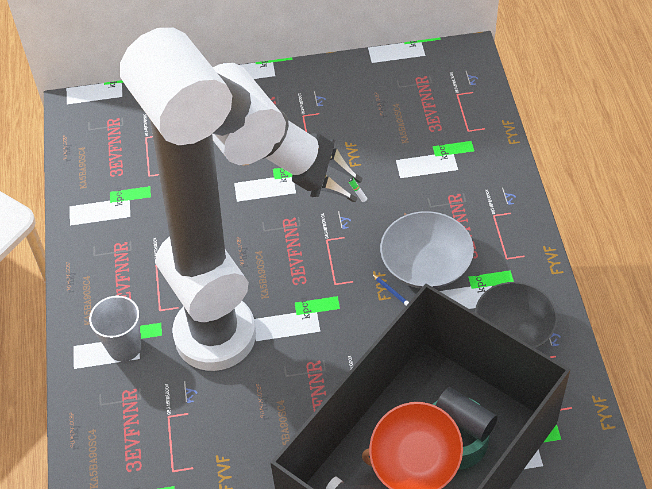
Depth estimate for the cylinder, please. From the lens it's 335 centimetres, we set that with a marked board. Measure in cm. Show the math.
Depth ≈ 335.0 cm, as given
No estimate is needed, so the answer is 335.0 cm.
